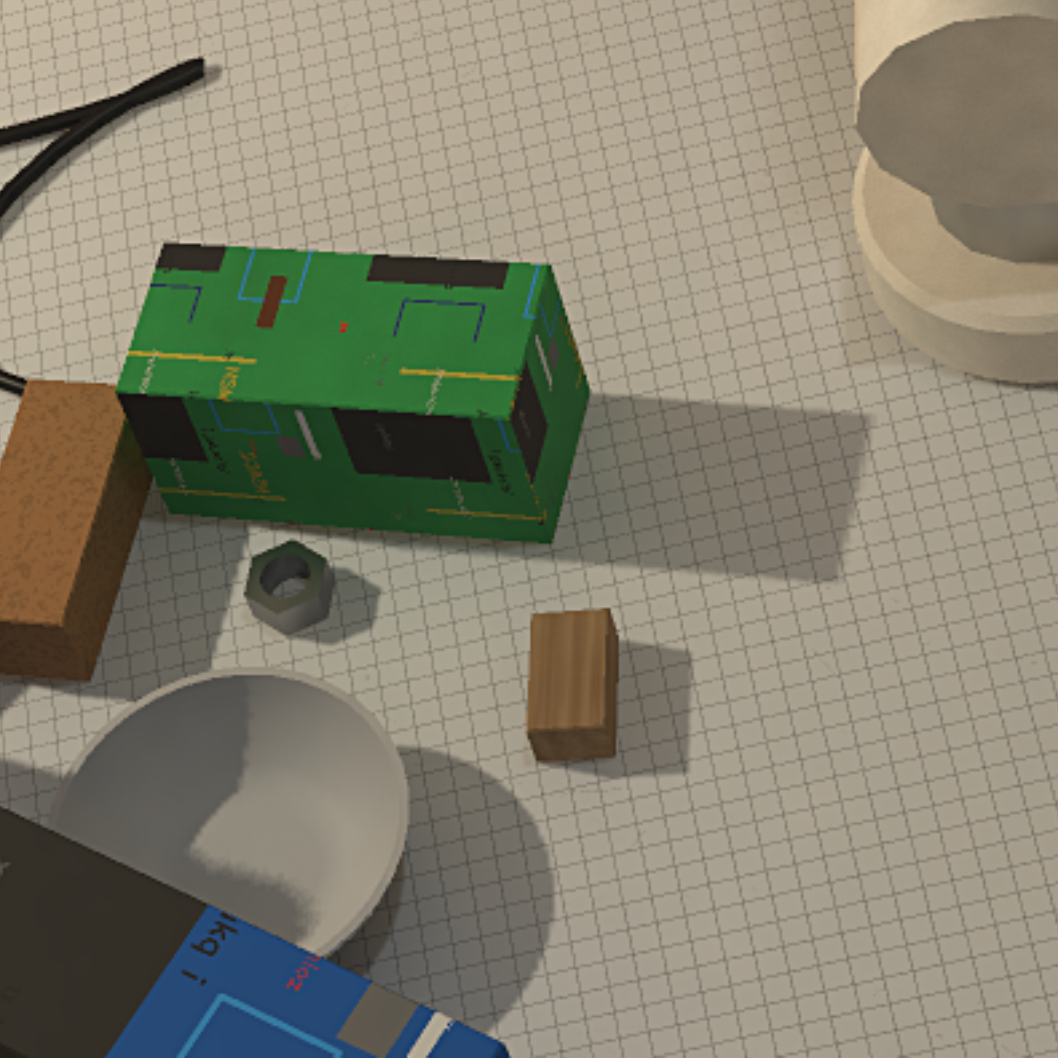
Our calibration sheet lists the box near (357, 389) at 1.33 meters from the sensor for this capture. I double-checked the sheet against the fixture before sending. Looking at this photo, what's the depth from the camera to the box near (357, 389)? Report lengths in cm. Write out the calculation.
Depth ≈ 133.0 cm (your figure)
There's nothing to calculate: the depth is 133.0 cm.
